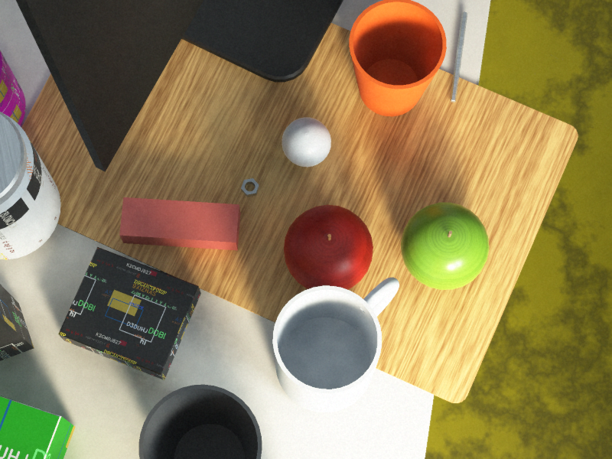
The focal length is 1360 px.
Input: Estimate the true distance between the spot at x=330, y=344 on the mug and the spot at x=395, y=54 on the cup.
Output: around 24.8 cm
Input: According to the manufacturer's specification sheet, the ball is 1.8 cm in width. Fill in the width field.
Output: 1.8 cm
